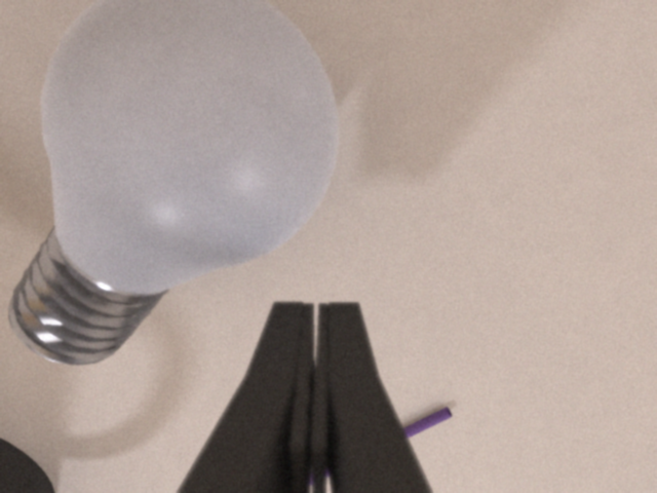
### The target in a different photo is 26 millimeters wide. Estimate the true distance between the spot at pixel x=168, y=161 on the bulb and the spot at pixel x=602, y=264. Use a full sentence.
The straight-line distance between the spot at pixel x=168, y=161 on the bulb and the spot at pixel x=602, y=264 is 113 millimeters.

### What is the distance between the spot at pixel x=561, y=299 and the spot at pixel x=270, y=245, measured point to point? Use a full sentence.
From the spot at pixel x=561, y=299 to the spot at pixel x=270, y=245 it is 91 millimeters.

